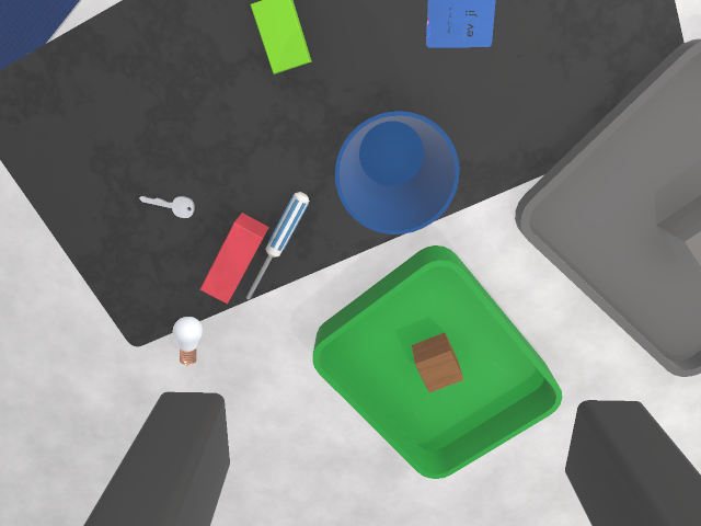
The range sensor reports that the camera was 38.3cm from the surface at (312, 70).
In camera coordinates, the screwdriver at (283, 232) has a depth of 41.6cm.
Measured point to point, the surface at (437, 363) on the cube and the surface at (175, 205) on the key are 25cm apart.
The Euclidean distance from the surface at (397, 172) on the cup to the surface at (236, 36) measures 15.3cm.
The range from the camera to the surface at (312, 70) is 38.3cm.
